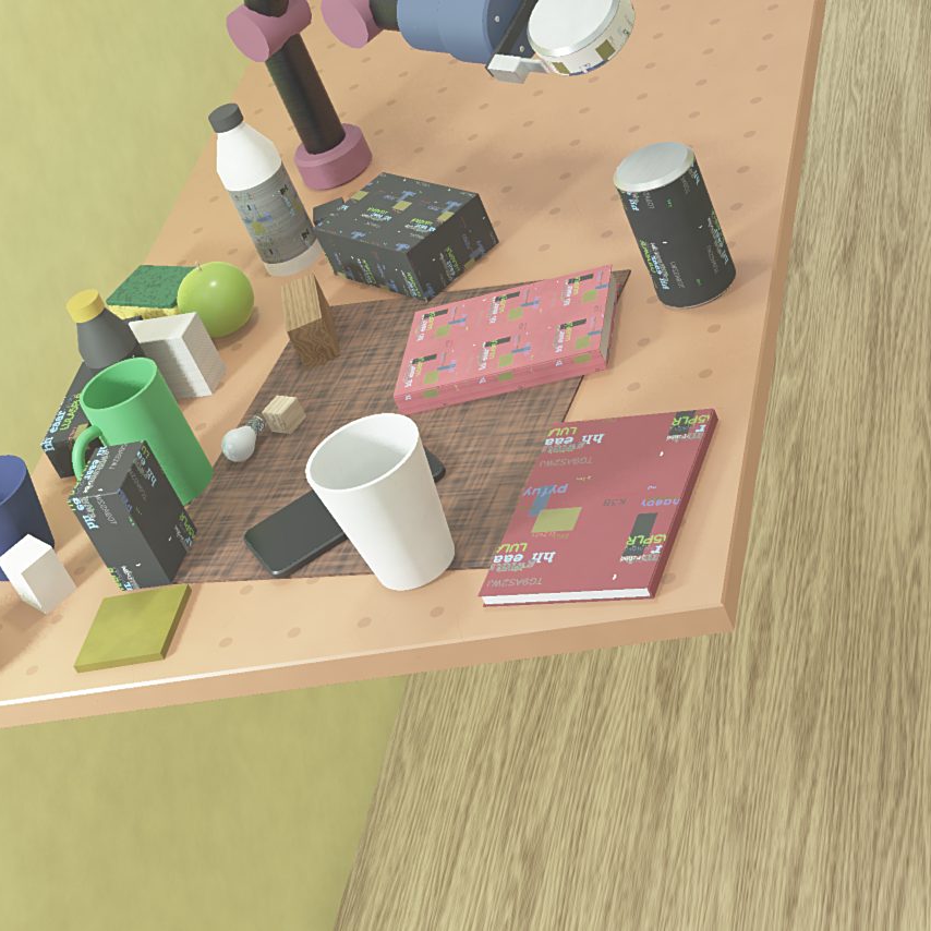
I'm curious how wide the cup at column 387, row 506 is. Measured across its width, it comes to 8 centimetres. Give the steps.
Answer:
True size ≈ 8.0 cm (from the question)
No estimate is needed, so the answer is 8.0 cm.
